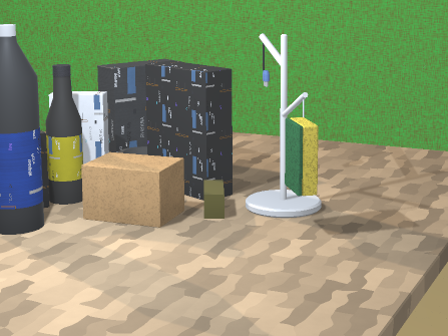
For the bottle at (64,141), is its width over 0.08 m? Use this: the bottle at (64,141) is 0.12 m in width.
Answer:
Yes.
